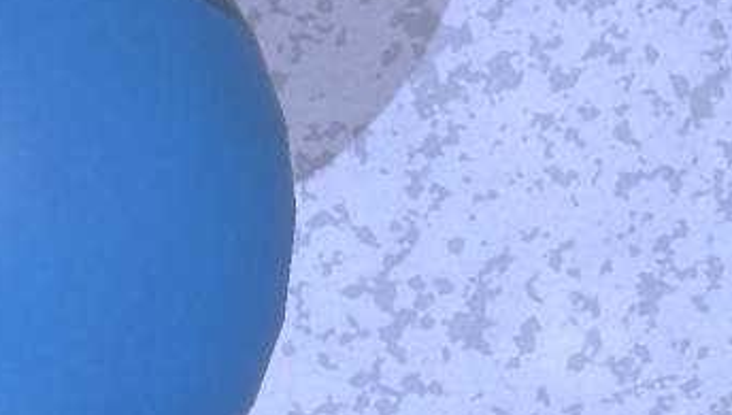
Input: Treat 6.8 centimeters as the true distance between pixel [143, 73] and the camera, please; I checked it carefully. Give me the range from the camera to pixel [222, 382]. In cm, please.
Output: roughly 7.6 cm
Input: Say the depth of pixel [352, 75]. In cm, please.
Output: roughly 11.5 cm
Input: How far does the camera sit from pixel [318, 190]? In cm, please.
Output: roughly 11.7 cm
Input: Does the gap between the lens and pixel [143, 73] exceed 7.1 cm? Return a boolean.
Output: false
